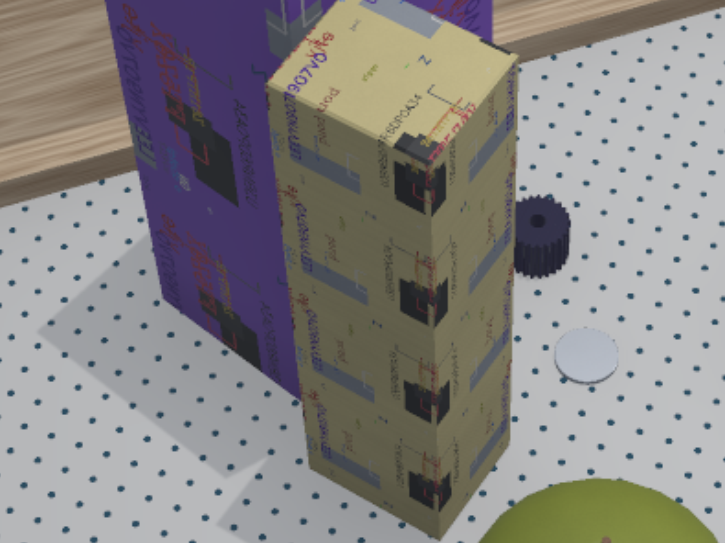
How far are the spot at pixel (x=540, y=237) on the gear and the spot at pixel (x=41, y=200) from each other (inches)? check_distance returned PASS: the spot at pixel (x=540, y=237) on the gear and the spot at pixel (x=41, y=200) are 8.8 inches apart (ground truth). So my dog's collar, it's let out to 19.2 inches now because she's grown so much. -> 8.8 inches
